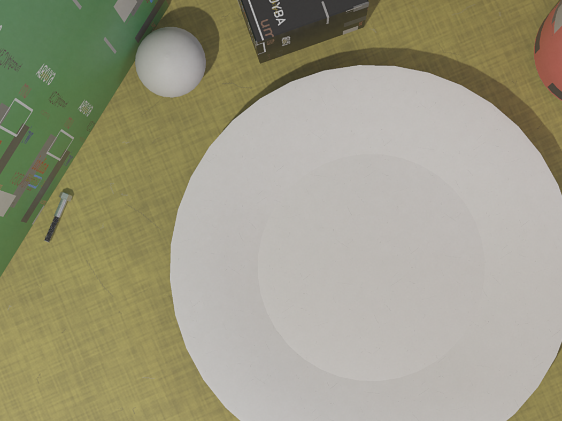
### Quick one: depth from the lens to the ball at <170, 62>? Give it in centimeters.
79.3cm

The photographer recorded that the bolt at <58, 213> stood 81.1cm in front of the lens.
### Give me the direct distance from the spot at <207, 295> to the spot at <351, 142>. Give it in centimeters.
11.8cm

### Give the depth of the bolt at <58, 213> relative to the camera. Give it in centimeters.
81.1cm

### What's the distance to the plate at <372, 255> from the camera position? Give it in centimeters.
80.7cm

